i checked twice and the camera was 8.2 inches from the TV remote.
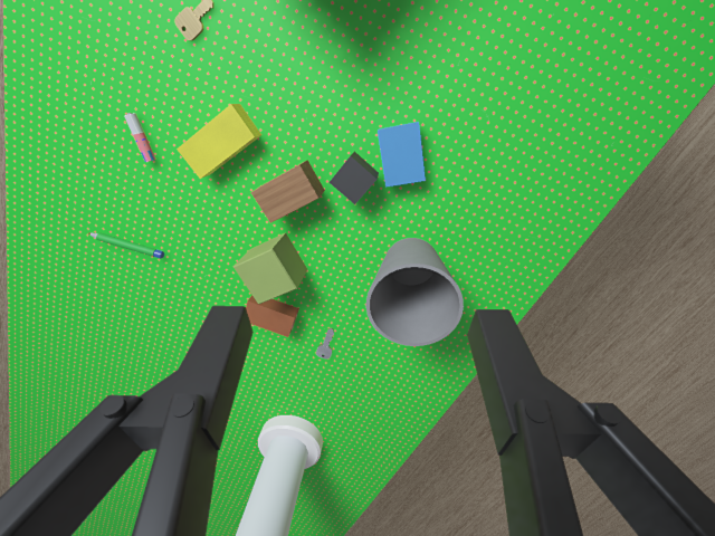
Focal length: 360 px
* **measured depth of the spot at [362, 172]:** 12.5 inches.
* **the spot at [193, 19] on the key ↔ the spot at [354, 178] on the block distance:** 7.5 inches.
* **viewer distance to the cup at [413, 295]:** 14.7 inches.
